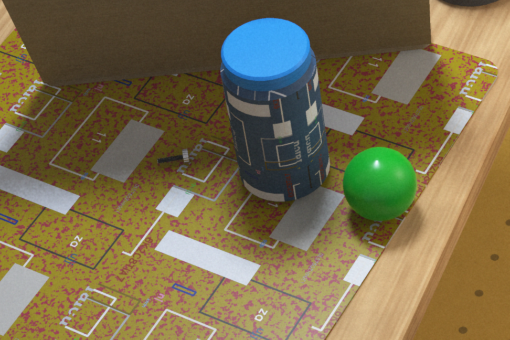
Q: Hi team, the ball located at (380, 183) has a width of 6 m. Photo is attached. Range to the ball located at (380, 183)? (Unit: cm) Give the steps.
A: 6 m can't be right, so I'll go by the picture.
Physical size ≈ 5.6 cm
Opposite edges: (342, 183), (416, 183)
Apparent size = 416 − 342 = 74 px
Focal length ≈ 1820 px
Distance from the camera = focal length × physical size / apparent size = 1820 × 5.6 / 74 = 137.7 cm
